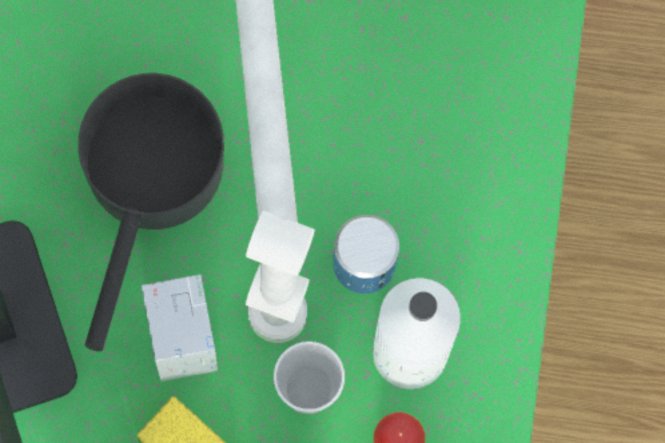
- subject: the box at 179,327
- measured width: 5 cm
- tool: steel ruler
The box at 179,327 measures 5 cm across.
